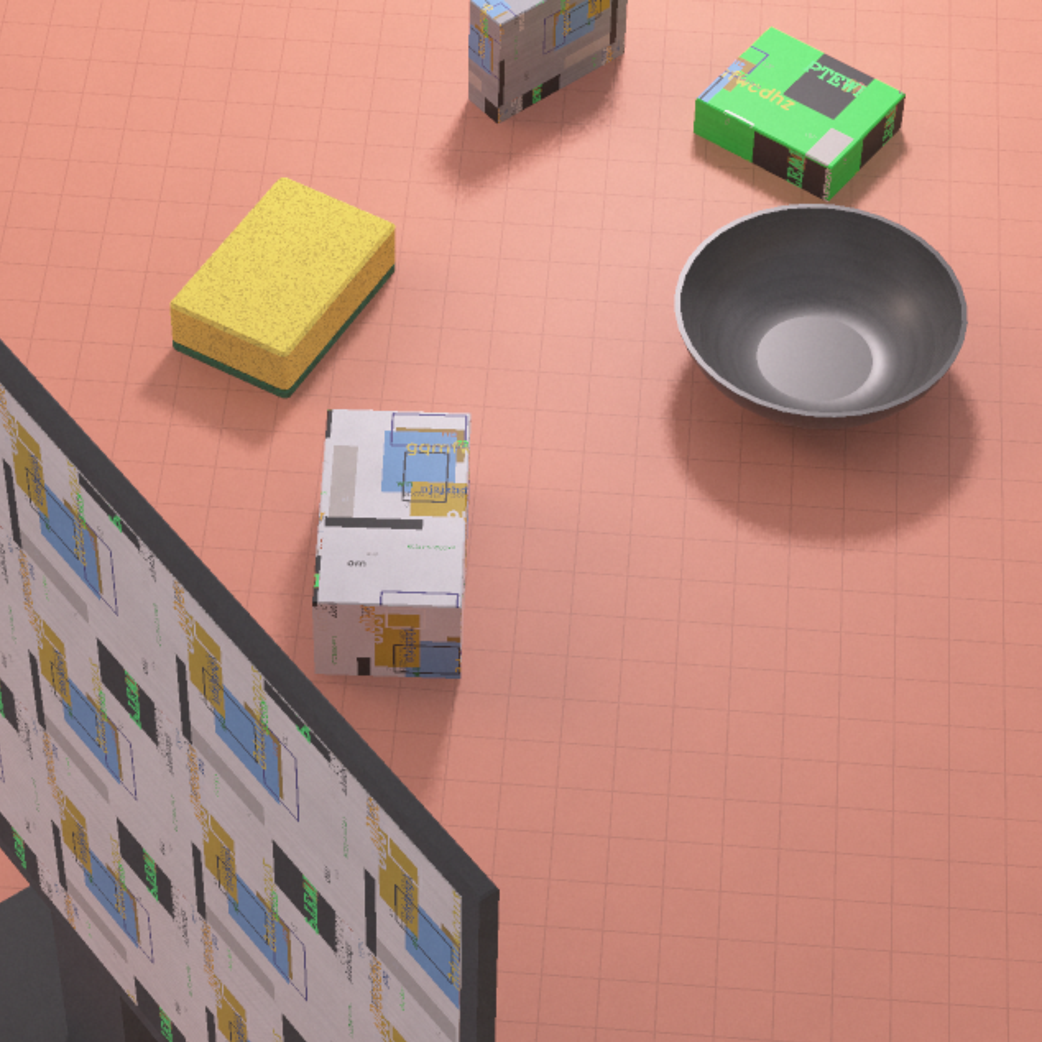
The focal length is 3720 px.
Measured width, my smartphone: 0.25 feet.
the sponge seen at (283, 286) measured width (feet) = 0.3
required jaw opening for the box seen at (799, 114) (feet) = 0.3
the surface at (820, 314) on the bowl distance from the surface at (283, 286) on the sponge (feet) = 1
